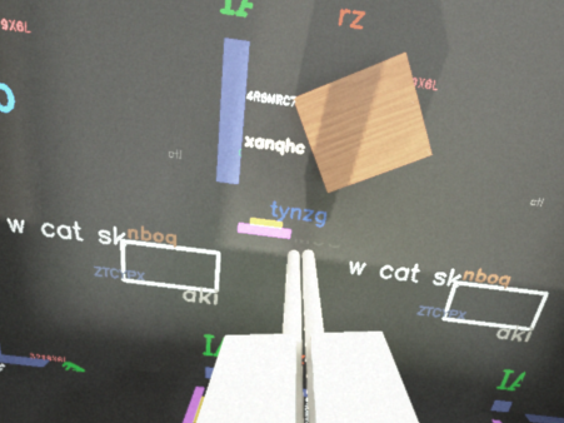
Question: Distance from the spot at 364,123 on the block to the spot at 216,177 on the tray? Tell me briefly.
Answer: About 6 cm, straight-line.

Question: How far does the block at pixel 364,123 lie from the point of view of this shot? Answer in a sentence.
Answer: I'd say 10 cm.

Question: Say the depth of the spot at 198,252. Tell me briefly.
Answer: About 14 cm from the camera.

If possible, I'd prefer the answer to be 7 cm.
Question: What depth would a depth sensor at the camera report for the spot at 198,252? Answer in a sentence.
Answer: The spot at 198,252 sits about 14 cm away.

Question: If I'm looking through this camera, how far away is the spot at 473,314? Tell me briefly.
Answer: Estimated at 14 cm.

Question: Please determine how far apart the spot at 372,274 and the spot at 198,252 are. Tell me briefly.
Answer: 7 cm or so.

